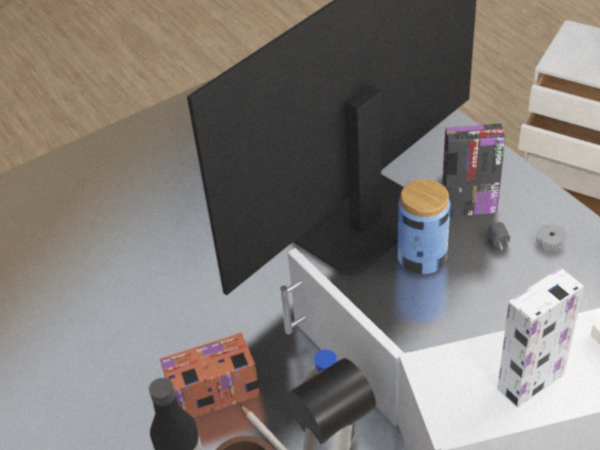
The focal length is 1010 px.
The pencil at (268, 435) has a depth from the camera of 1.43 m.
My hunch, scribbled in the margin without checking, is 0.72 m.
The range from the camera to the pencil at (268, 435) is 1.43 m.
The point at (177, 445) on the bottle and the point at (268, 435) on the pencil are 0.19 m apart.
